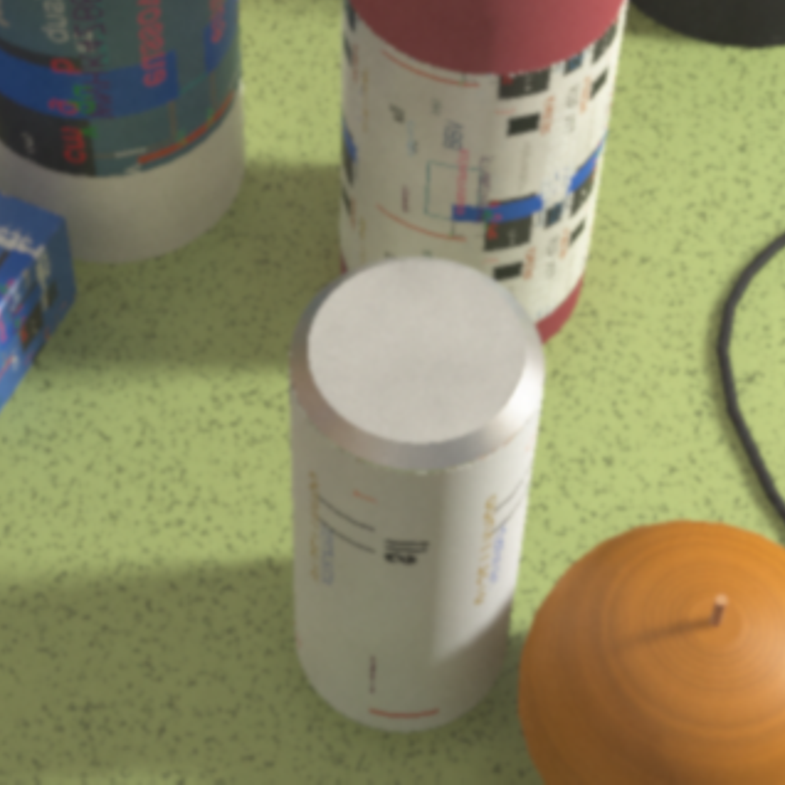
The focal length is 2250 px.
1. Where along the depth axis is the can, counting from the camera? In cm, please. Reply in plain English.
Estimated at 45.7cm.
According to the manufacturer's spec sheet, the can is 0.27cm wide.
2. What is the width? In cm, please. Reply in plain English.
That 0.27cm doesn't fit this picture. I'd estimate 5.1cm.
